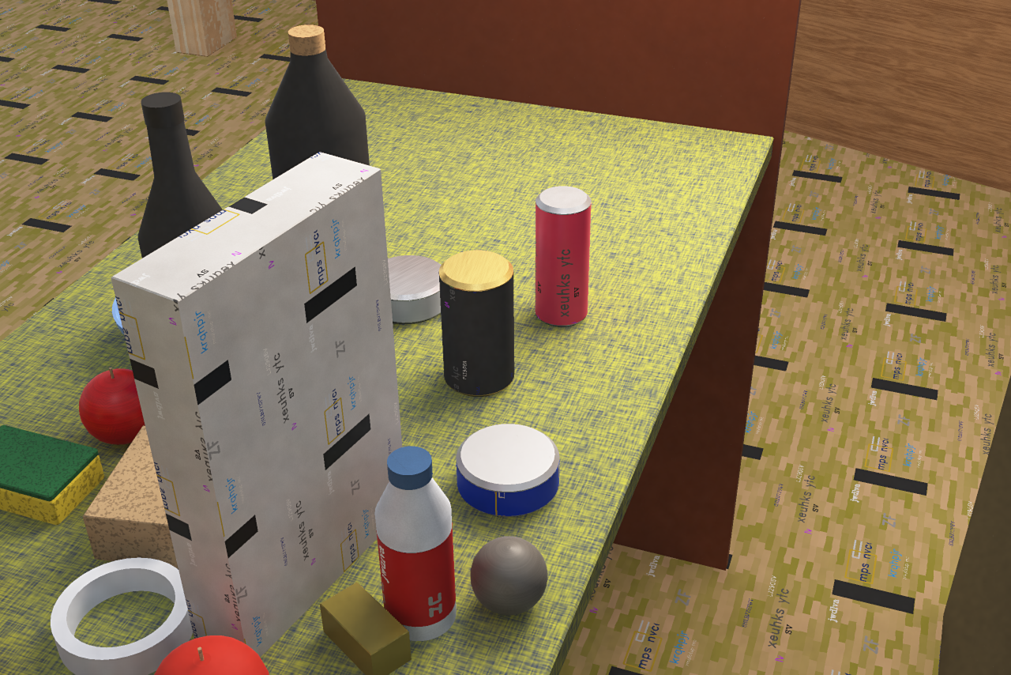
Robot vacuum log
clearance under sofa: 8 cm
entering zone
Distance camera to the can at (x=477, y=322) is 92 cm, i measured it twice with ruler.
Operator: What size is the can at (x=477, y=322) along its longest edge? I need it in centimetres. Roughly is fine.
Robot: Along its longest axis, the can at (x=477, y=322) measures 12 cm.
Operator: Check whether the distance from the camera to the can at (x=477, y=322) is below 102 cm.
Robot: yes
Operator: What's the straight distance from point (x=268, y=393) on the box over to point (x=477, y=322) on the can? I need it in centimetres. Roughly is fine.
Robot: The segment joining point (x=268, y=393) on the box and point (x=477, y=322) on the can has a length of 27 cm.
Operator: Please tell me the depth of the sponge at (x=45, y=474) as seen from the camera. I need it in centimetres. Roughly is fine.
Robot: The sponge at (x=45, y=474) has a depth from the camera of 85 cm.
